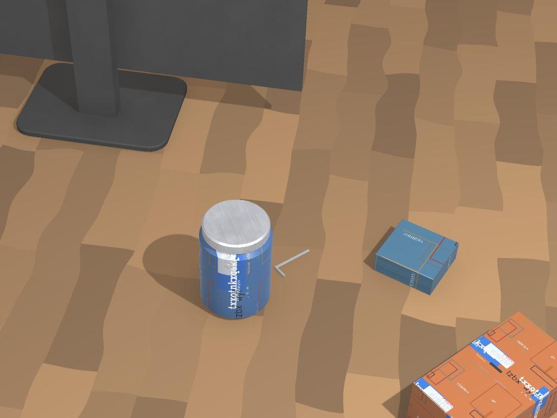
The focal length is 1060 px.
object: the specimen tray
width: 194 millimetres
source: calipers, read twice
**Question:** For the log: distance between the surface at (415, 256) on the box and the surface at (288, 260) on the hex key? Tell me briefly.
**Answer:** roughly 159 millimetres

